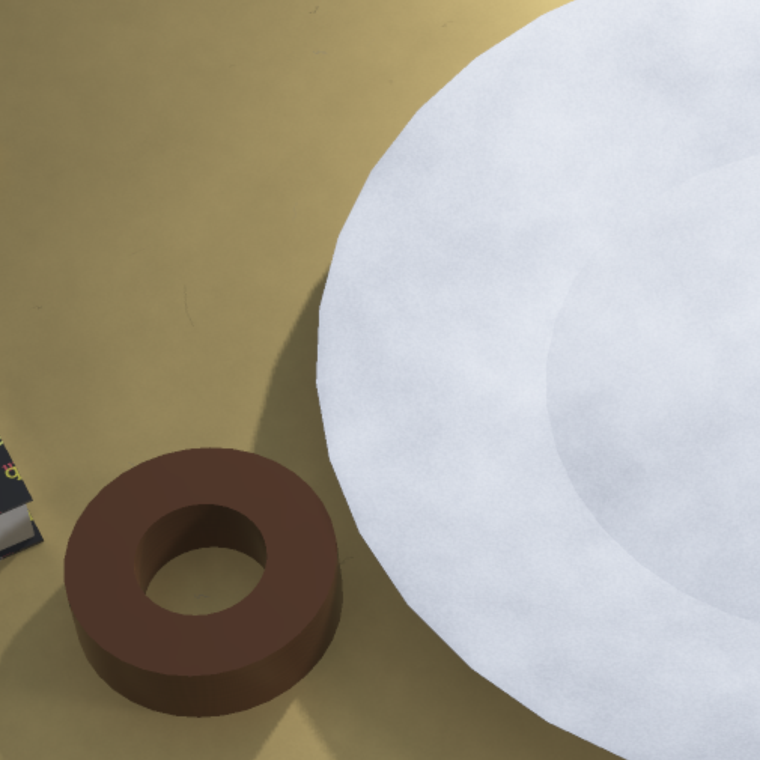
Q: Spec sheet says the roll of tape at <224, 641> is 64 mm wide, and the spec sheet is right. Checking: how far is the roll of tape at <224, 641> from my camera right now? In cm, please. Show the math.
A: Actual span = 6.4 cm, as given
Opposite edges: (73, 615), (336, 549)
Apparent span = sqrt((336 - 73)^2 + (615 - 549)^2) = 271 px
Focal length: about 3280 px
Distance from the camera = focal length * actual span / apparent span = 3280 * 6.4 / 271 = 77.5 cm
